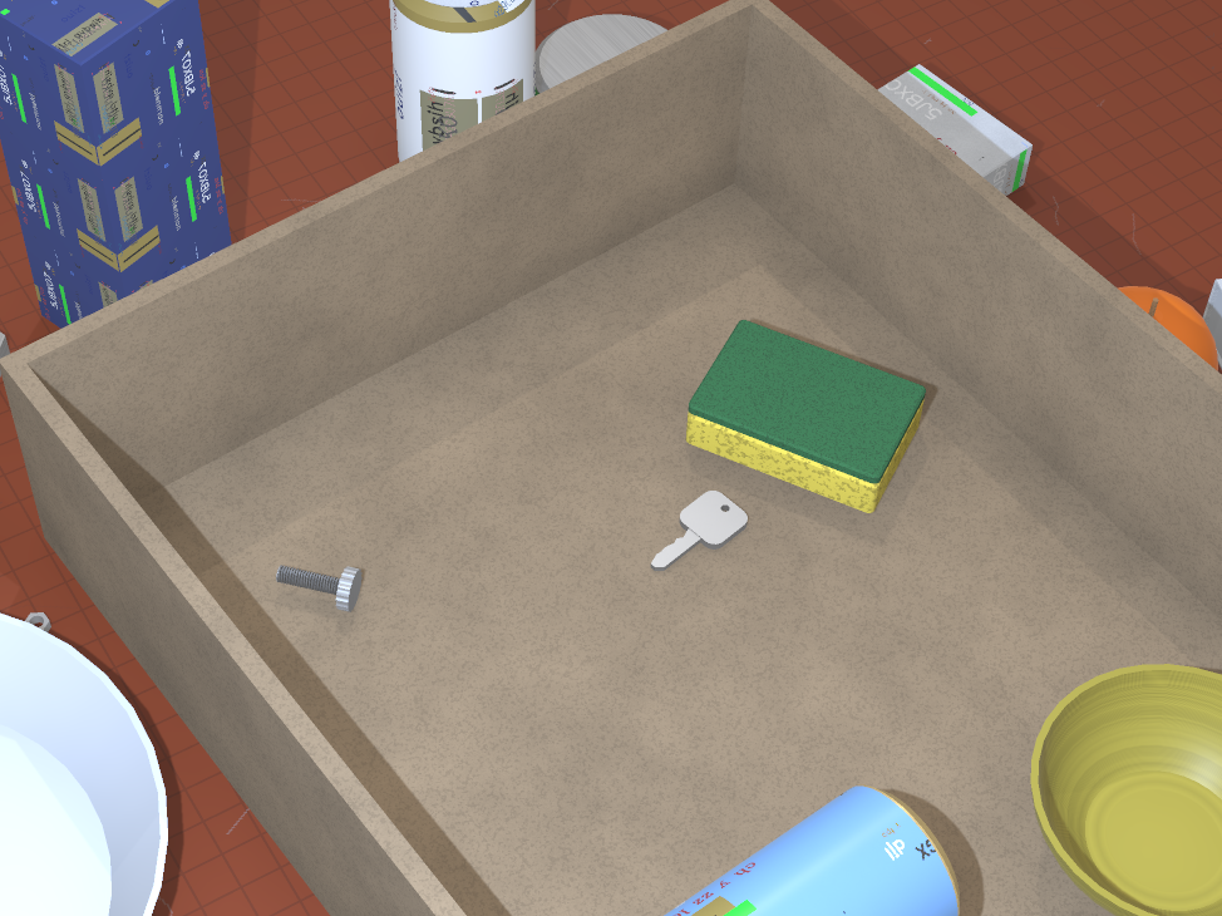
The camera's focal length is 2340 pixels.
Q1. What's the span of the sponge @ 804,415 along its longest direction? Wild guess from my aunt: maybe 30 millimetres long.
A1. 98 millimetres.

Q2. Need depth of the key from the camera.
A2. 1046 millimetres.

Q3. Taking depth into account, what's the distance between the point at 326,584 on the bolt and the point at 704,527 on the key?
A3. 170 millimetres.

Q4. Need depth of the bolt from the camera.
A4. 1012 millimetres.

